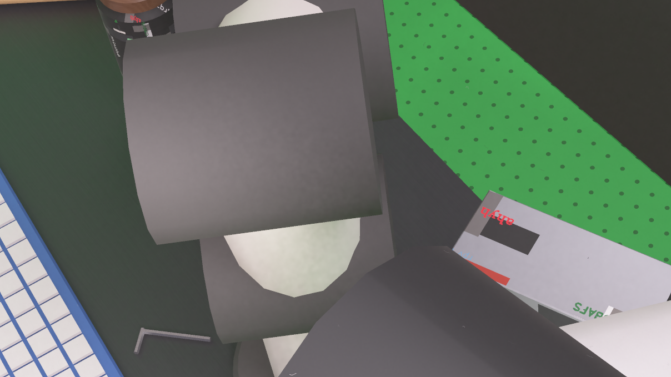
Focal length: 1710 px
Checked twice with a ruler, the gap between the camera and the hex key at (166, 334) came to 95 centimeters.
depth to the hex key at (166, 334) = 95 centimeters
